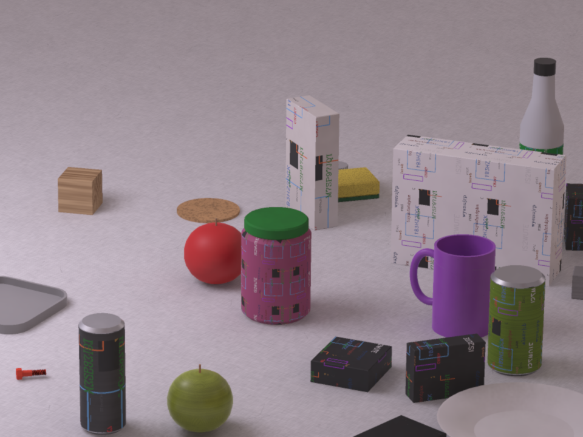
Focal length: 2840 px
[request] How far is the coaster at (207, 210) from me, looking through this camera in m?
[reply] 3.95 metres
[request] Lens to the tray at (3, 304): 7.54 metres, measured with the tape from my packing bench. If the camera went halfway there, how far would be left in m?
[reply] 3.77 metres
